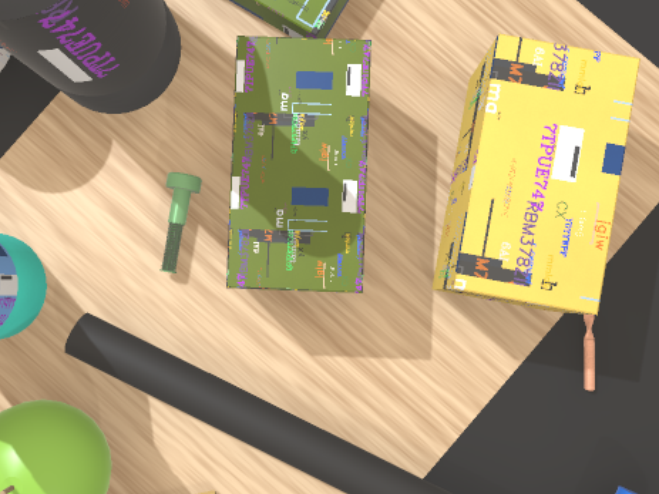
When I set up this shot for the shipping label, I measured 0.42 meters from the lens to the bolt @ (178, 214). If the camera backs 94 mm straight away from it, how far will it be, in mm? 514
